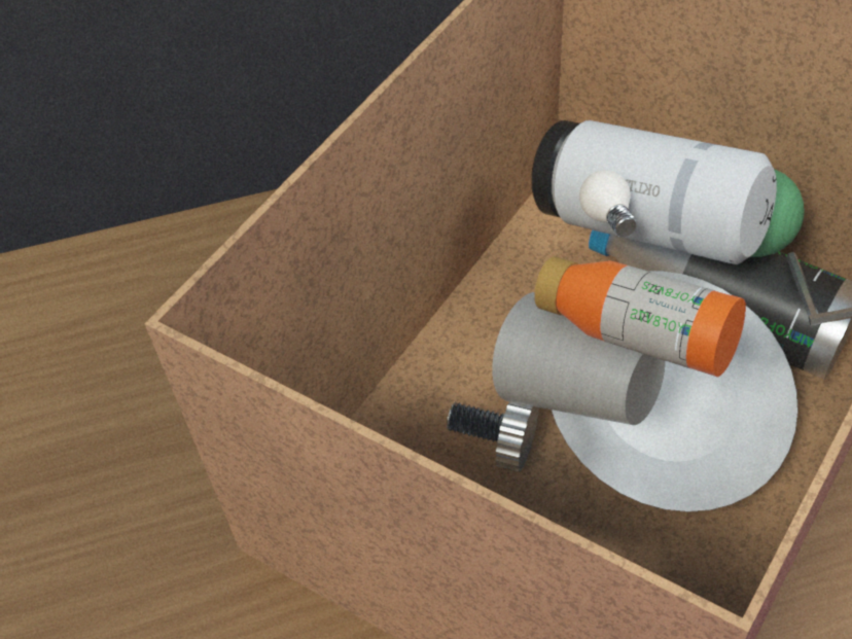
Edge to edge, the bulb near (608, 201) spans 1.1 inches.
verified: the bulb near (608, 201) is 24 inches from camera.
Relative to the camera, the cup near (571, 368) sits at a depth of 22.9 inches.
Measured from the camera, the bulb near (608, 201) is 24 inches away.
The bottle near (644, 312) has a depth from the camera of 21.4 inches.
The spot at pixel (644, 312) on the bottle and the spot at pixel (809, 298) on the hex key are 6.5 inches apart.
